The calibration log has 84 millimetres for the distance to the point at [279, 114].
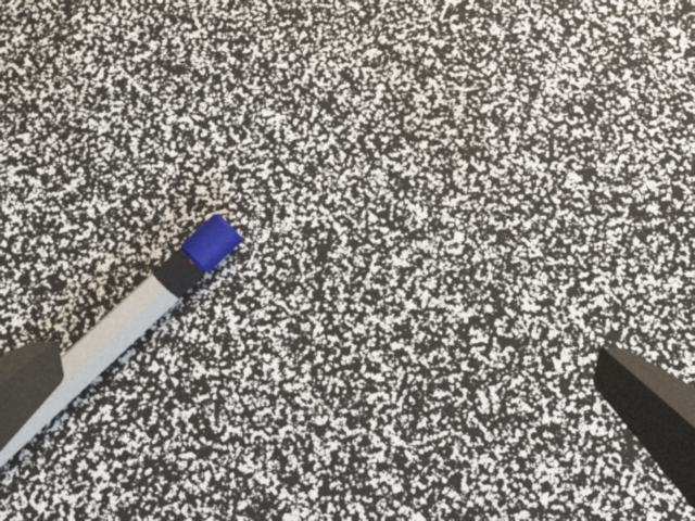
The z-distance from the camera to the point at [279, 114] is 84 millimetres.
